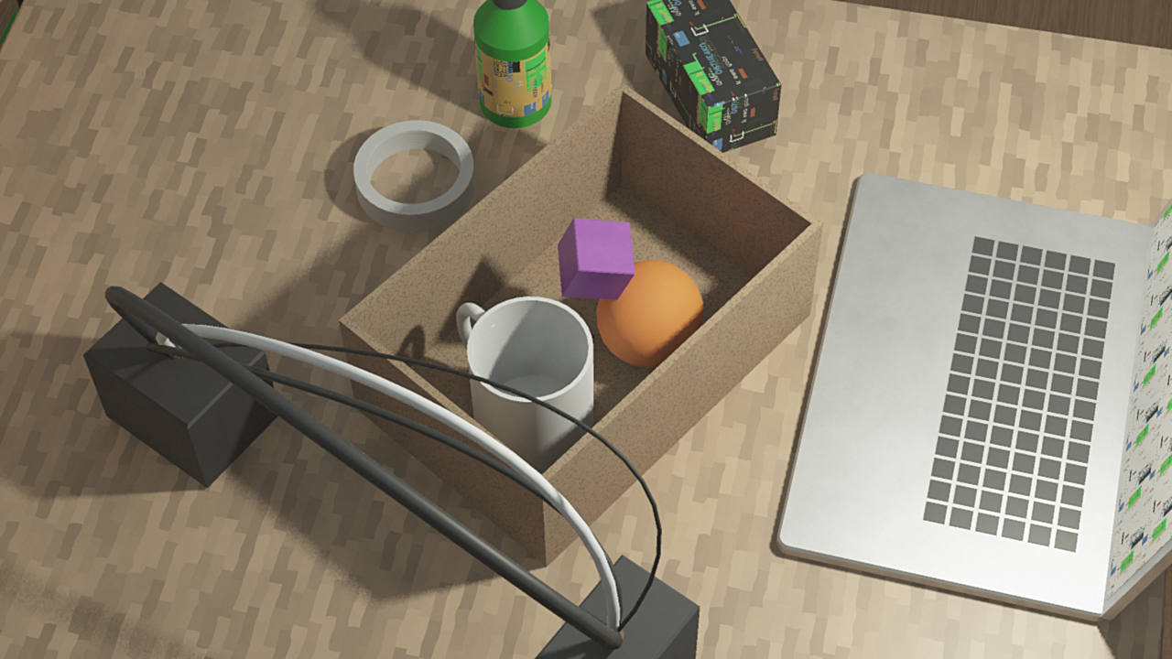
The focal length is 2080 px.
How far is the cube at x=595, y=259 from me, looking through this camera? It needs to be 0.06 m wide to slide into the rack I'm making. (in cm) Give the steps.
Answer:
Real size ≈ 5.6 cm
Opposite edges: (559, 256), (633, 261)
Size in the image = √((633 − 559)² + (261 − 256)²) = 74 px
Depth = focal length × real size / size in the image = 2080 × 5.6 / 74 = 157.4 cm
